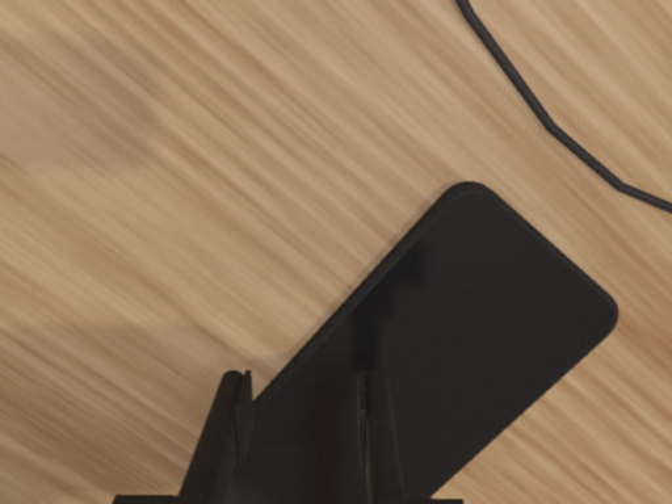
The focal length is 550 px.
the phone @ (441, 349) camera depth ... 17.2 centimeters.
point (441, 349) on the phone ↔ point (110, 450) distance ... 12.2 centimeters.
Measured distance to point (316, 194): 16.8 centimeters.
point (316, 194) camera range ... 16.8 centimeters.
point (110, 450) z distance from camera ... 19.7 centimeters.
